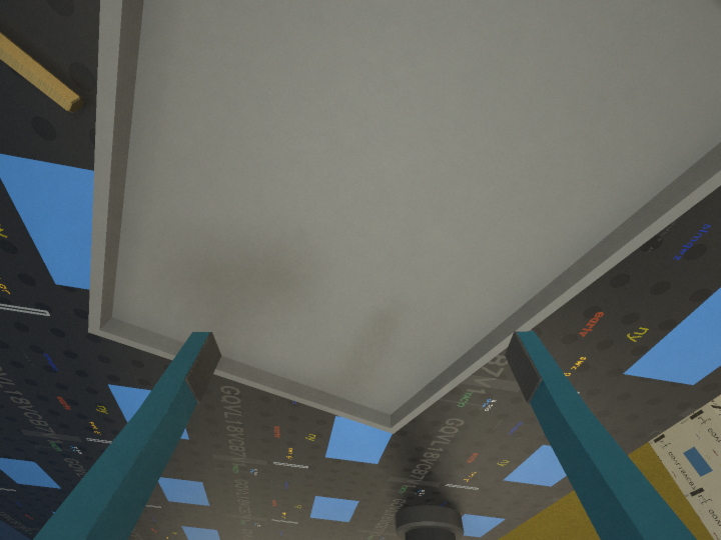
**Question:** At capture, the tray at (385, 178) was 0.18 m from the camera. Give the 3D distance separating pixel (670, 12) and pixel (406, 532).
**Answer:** Approx. 0.636 m

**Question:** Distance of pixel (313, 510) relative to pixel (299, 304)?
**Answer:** Approx. 0.469 m

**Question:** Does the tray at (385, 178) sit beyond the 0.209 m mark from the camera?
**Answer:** No

